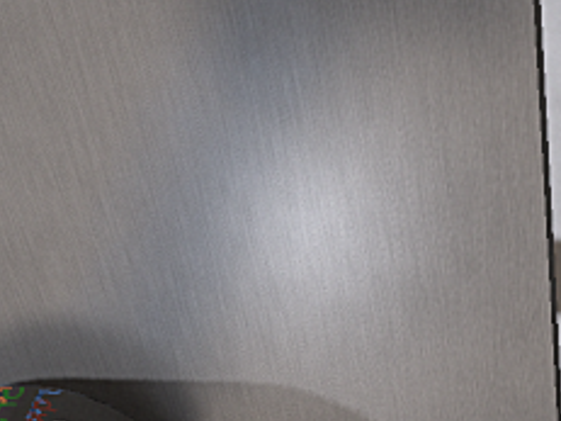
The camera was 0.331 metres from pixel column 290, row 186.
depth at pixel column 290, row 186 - 0.331 metres
